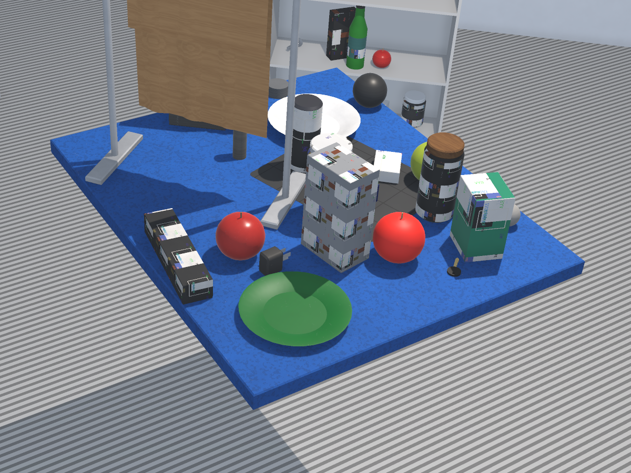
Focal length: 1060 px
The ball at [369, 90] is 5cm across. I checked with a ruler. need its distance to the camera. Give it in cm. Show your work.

True size = 5.0 cm, as given
Edges: (353, 90), (386, 90)
Apparent size = 386 − 353 = 33 px
Distance = focal length × true size / apparent size = 1060 × 5.0 / 33 = 160.6 cm
